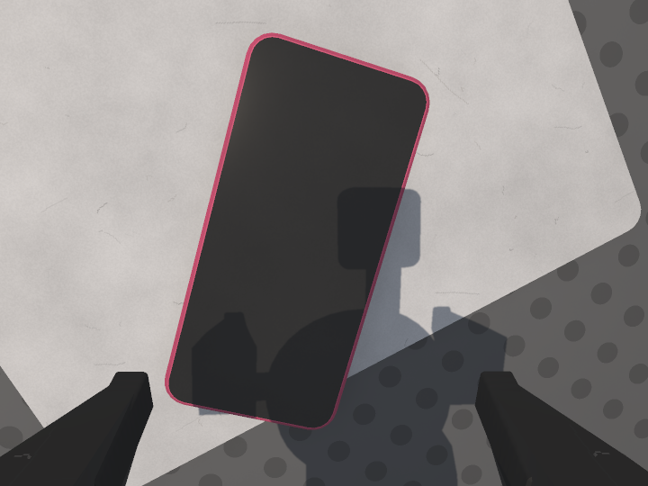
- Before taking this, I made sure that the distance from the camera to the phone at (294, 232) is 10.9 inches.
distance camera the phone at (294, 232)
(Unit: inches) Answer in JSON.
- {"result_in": 10.9}
